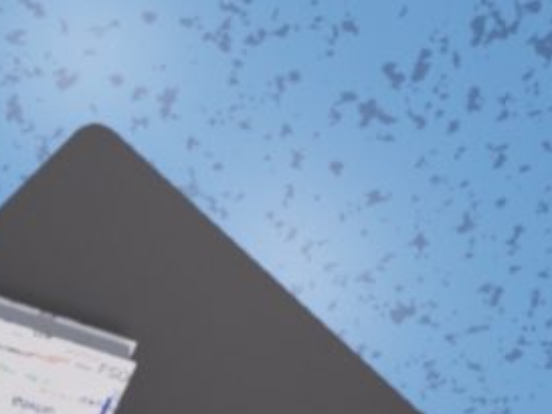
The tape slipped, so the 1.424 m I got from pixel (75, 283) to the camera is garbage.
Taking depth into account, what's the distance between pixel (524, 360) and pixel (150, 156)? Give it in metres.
Roughly 0.168 m in a straight line.
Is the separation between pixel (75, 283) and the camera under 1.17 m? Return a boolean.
True
